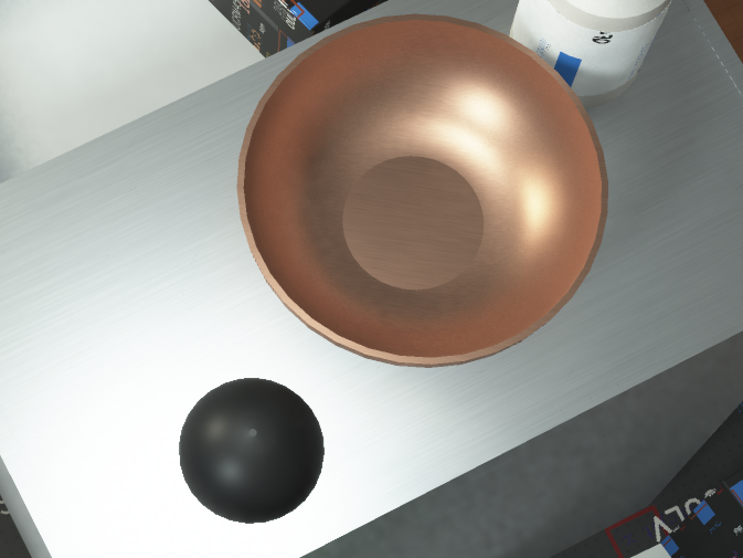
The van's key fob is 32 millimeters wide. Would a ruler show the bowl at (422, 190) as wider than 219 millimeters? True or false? false
